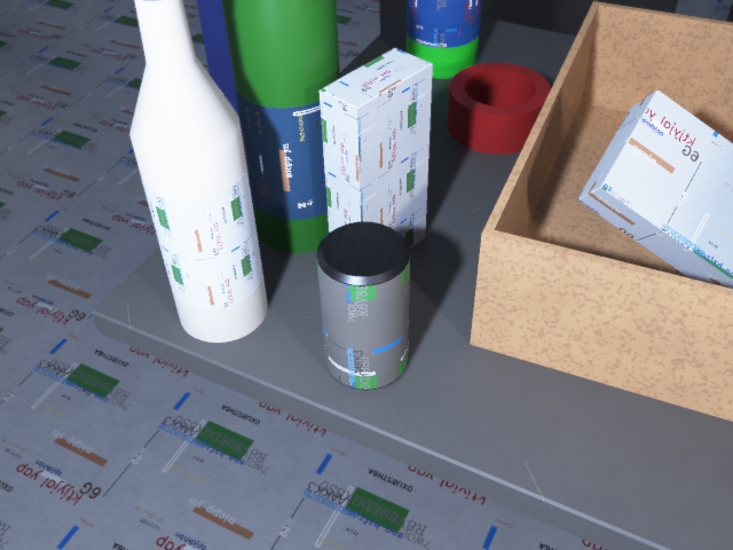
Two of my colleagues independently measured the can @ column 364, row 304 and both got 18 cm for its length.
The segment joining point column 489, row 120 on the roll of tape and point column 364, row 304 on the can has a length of 48 cm.
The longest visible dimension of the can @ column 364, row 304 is 18 cm.
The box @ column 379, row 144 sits 85 cm from the camera.
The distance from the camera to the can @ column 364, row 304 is 75 cm.
